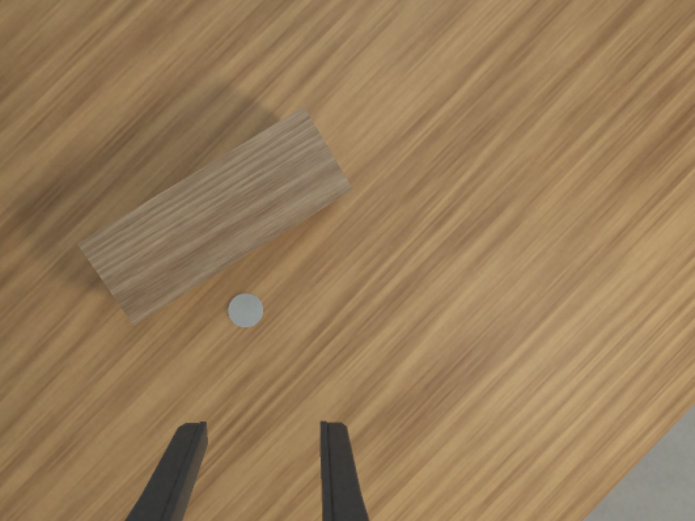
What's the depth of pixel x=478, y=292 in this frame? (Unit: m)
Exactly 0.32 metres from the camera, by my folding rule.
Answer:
0.32
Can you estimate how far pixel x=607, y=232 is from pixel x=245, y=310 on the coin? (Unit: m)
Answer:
0.264
